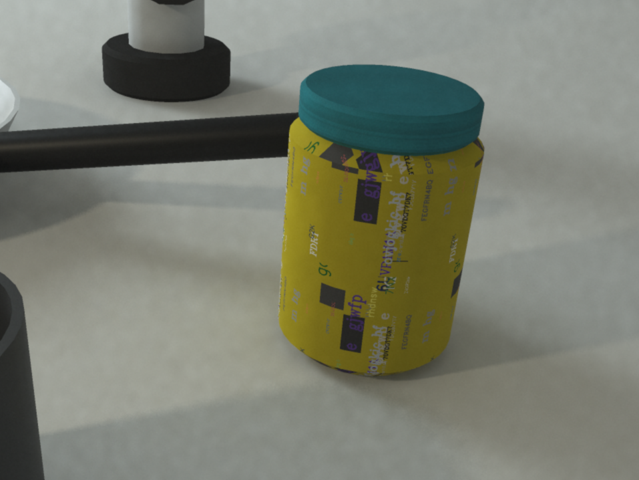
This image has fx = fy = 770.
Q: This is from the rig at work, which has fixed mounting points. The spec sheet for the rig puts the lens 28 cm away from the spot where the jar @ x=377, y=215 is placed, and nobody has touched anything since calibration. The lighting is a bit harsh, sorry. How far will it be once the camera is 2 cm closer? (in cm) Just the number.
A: 26
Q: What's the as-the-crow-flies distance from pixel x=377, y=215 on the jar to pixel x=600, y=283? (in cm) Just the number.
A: 18.3
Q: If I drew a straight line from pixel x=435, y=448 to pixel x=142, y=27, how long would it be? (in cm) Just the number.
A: 45.4
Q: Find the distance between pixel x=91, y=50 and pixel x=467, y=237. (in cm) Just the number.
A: 55.1
